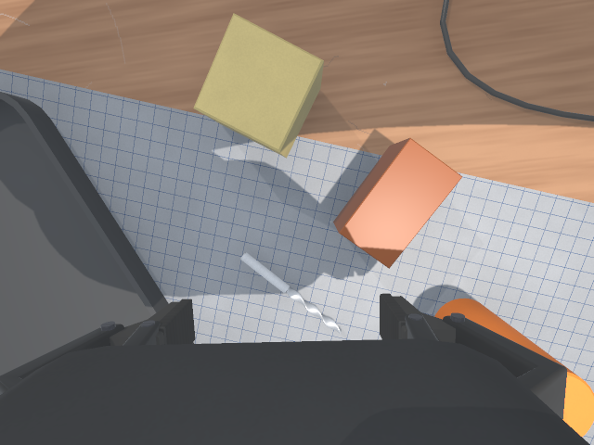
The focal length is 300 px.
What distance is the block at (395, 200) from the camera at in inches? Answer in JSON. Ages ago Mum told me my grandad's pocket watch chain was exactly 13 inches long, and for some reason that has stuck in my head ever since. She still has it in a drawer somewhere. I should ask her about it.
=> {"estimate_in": 5.8}
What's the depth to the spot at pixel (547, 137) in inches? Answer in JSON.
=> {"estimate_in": 6.9}
